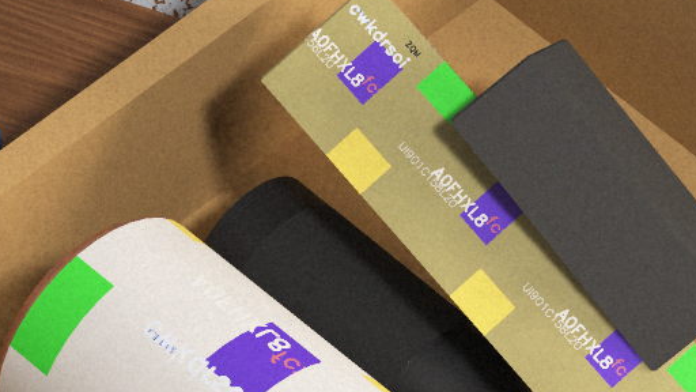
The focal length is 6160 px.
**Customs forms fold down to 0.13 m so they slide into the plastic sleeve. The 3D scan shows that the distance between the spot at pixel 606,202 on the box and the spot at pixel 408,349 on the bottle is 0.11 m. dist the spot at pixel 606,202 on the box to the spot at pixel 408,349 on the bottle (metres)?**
0.11

